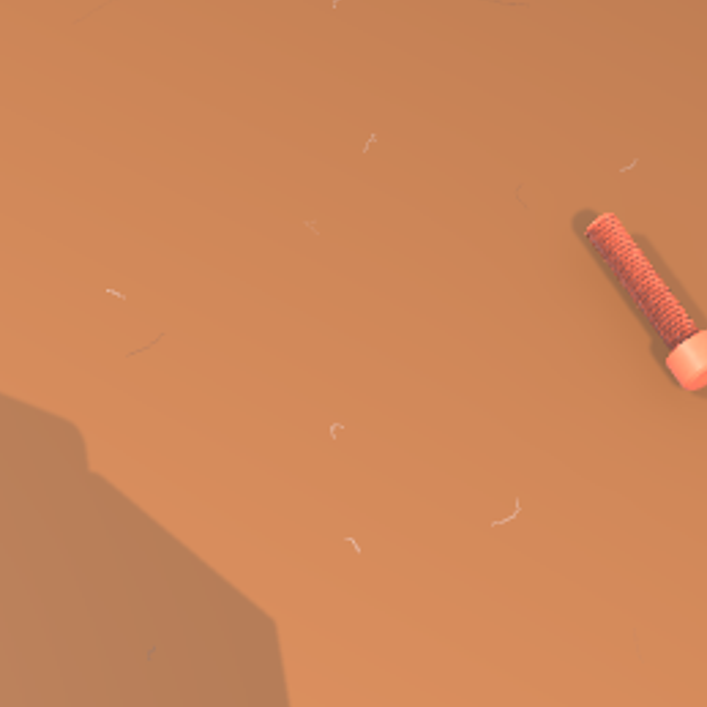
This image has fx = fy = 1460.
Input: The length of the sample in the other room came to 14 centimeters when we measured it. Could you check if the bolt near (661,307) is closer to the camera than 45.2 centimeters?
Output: yes
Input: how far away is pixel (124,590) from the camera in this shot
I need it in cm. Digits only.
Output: 28.4
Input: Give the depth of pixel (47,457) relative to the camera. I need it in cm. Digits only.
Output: 29.7
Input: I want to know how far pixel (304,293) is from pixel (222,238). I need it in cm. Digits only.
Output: 2.3
